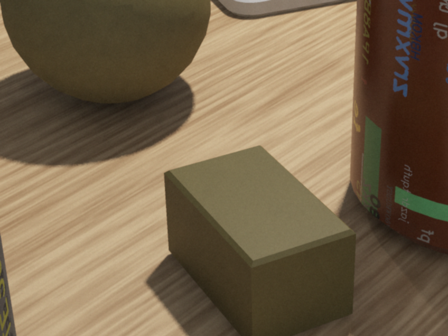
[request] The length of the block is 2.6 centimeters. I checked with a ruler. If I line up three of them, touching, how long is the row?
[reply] 7.8 centimeters
